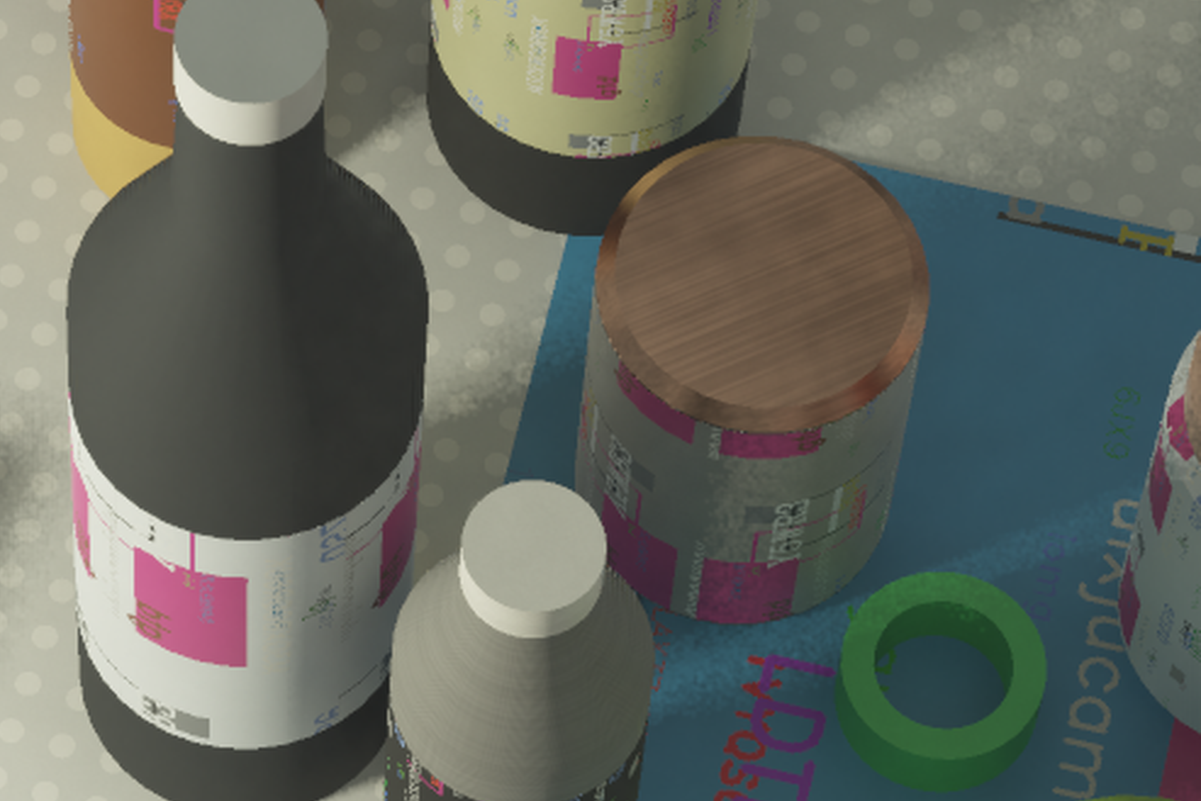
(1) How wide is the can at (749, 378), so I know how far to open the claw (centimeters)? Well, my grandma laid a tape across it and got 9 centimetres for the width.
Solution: 9 centimetres
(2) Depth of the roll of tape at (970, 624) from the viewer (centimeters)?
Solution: around 212 centimetres
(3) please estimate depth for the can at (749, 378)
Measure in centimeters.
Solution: around 202 centimetres
